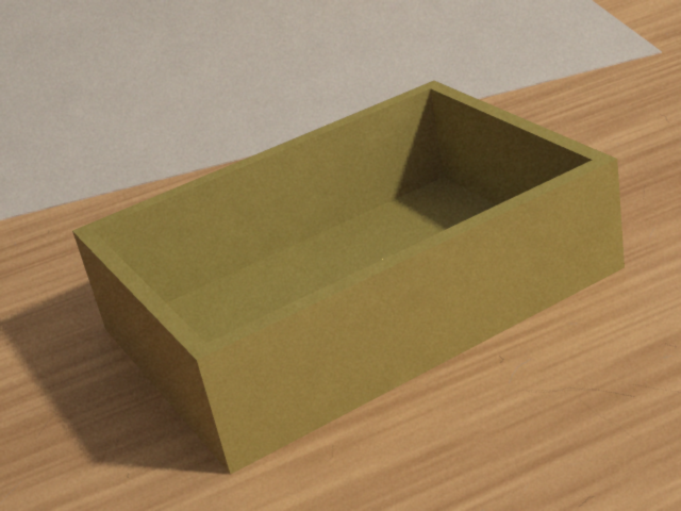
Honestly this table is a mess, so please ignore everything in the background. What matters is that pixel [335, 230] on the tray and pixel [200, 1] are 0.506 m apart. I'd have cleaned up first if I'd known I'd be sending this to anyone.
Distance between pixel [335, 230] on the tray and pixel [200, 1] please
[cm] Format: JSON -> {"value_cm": 50.6}
